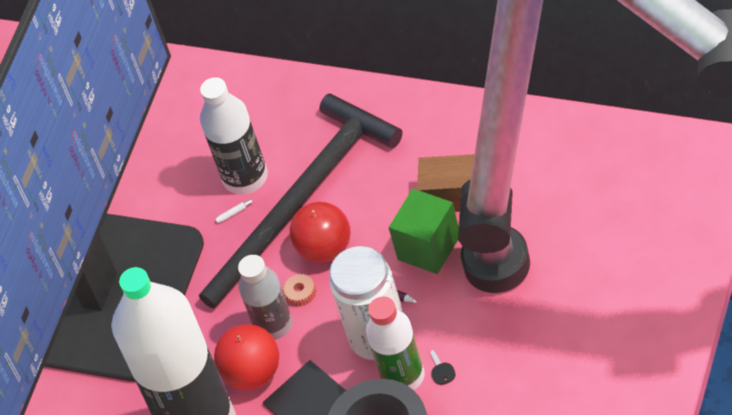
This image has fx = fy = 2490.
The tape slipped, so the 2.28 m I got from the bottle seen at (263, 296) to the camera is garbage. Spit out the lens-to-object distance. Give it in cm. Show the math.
Physical span: about 4.6 cm
Edge pixels: (244, 304), (282, 290)
Apparent span = sqrt((282 - 244)^2 + (304 - 290)^2) = 40 px
Depth = focal length * physical span / apparent span = 2490 * 4.6 / 40 = 286.4 cm
